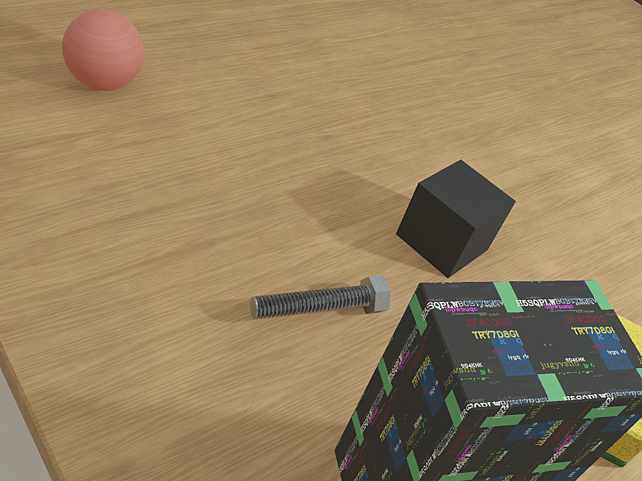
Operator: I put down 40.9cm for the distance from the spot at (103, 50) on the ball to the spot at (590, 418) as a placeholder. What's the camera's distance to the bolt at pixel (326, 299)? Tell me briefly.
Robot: Somewhere near 49.9cm.
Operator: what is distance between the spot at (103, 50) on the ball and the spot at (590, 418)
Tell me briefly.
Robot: Approximately 45.7cm.
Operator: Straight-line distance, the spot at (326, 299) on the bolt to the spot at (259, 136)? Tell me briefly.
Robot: 19.8cm or so.
